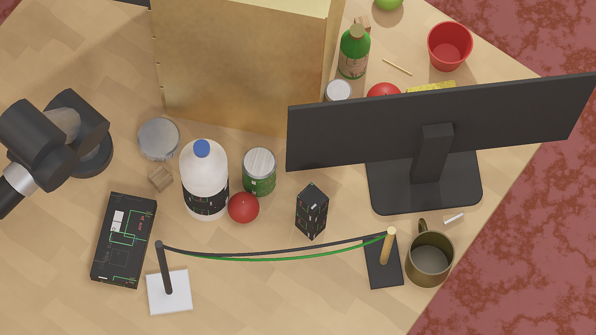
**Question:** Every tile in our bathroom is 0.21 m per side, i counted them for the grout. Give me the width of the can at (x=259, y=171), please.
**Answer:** 0.06 m

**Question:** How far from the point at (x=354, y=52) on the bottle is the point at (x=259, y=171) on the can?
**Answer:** 0.3 m

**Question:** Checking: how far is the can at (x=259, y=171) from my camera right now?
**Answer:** 3.08 m

